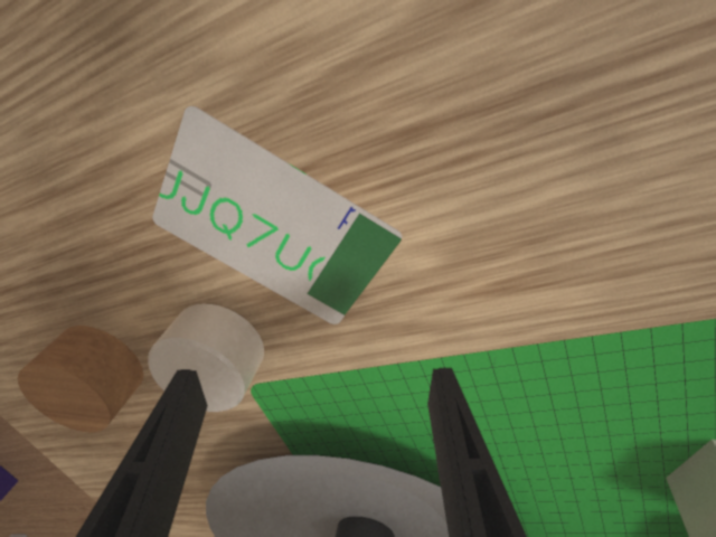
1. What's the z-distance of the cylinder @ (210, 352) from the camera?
around 7 inches
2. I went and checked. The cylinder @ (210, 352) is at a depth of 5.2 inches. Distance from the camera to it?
5.2 inches
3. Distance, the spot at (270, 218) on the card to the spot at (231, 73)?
around 1.5 inches
